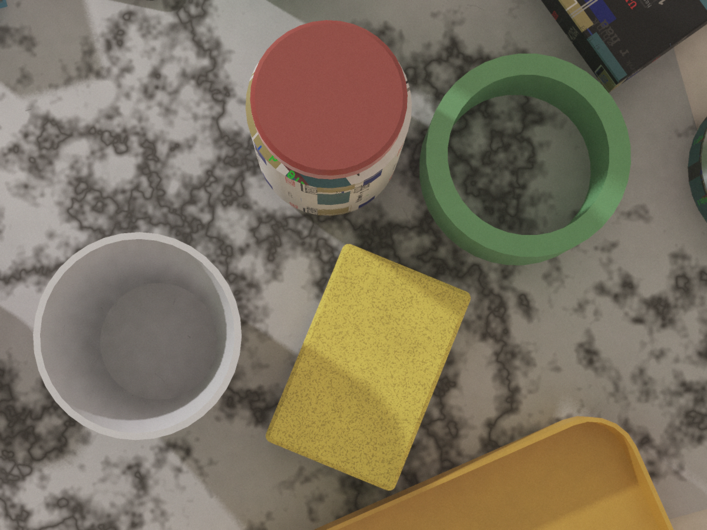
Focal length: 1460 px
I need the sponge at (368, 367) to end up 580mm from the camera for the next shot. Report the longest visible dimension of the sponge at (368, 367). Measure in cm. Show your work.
Distance from the camera ~ 68.5 cm
Edges: (328, 466), (409, 268)
Size in the image = sqrt((409 - 328)**2 + (466 - 268)**2) = 214 px
Real size = distance from the camera * size in the image / focal length = 68.5 * 214 / 1460 = 10.0 cm
